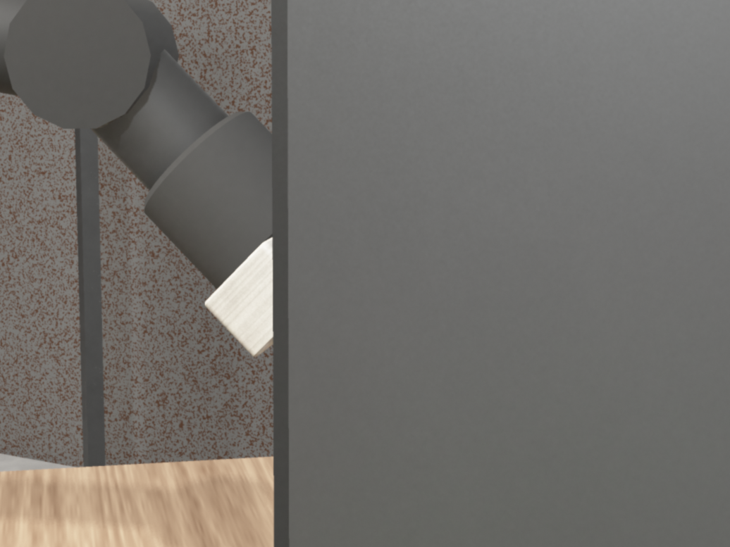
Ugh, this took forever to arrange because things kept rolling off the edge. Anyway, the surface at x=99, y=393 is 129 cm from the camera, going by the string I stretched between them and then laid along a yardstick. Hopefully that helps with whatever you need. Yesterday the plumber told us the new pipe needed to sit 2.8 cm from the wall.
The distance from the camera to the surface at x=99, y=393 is 129 cm.
